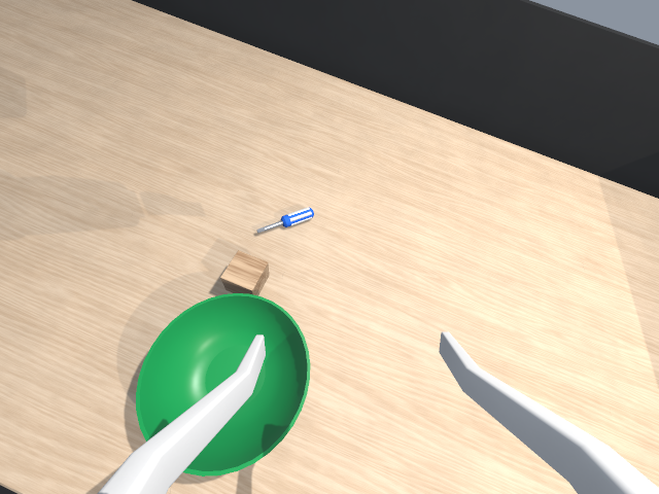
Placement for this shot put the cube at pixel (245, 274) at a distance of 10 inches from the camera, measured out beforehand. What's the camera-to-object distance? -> 10 inches
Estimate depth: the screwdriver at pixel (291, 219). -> 12.5 inches
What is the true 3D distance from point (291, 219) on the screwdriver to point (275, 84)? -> 12.1 inches
